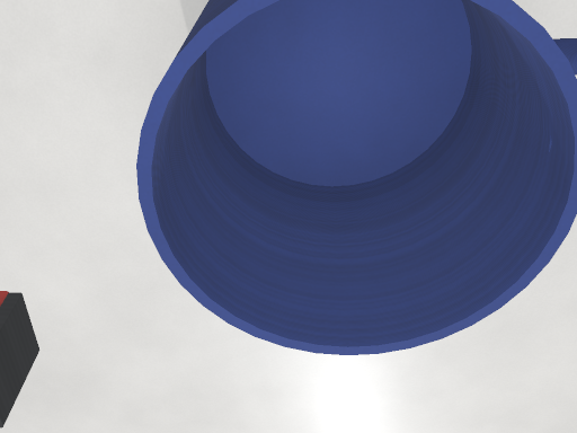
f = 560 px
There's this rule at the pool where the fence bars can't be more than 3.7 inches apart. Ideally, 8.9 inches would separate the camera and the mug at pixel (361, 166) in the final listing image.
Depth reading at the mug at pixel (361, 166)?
Approximately 7.9 inches
